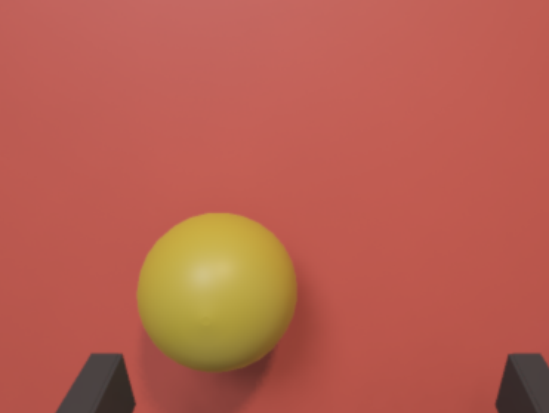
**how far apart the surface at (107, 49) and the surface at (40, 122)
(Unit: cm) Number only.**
3

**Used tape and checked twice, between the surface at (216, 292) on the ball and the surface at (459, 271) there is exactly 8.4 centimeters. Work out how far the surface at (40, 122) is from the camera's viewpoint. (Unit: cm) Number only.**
14.8

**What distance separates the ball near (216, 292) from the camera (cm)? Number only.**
11.1

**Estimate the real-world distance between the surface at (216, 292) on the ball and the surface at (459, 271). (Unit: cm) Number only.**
8.4

